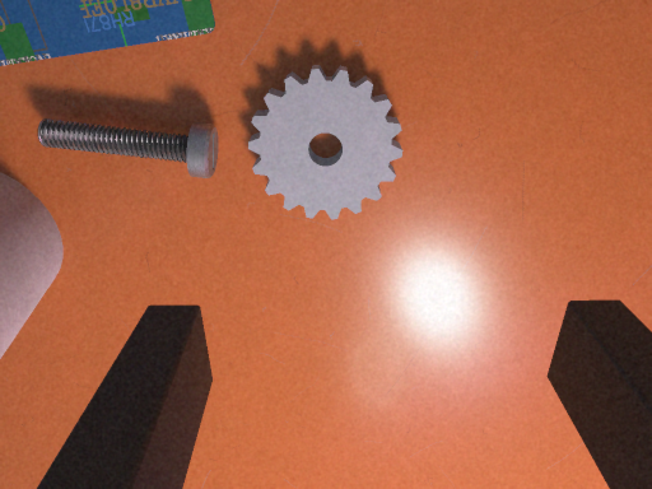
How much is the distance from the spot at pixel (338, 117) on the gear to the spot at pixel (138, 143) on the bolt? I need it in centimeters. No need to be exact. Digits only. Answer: 7
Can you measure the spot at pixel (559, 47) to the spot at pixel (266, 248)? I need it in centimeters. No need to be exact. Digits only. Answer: 13
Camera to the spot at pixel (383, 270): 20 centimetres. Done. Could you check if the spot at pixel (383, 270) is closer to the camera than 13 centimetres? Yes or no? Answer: no
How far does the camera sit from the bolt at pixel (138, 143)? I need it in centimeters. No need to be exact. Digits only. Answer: 16
